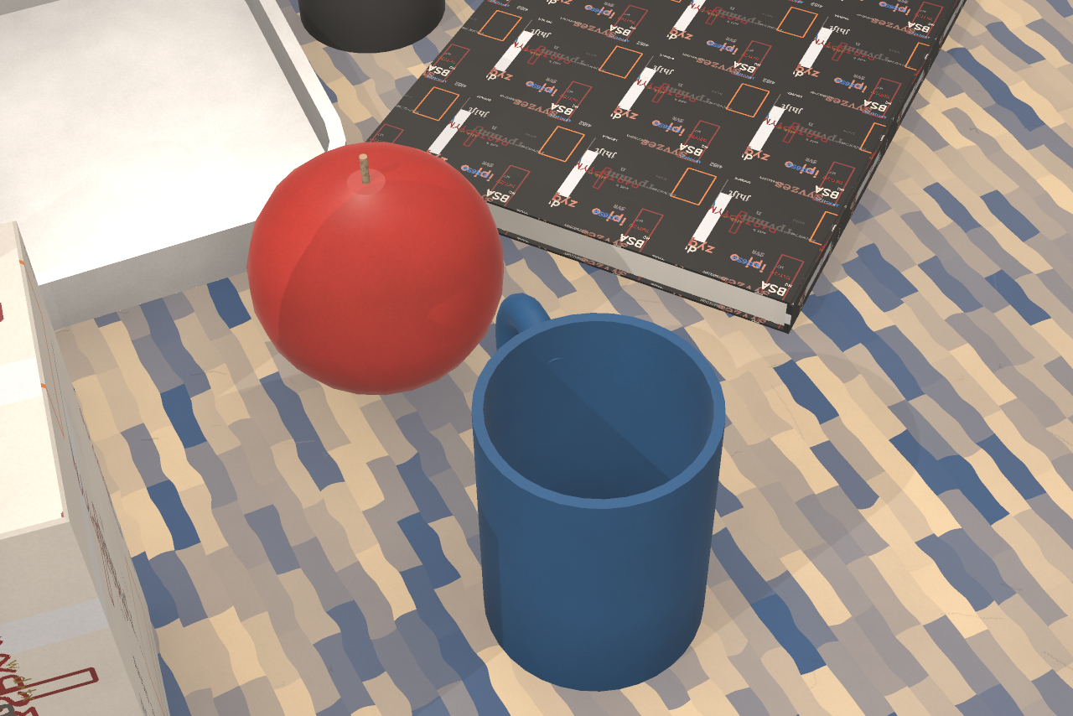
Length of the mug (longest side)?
roughly 10.9 cm
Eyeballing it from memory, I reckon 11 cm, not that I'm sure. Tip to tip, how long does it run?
roughly 10.9 cm
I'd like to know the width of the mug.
roughly 6.3 cm
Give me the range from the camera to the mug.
roughly 49.3 cm
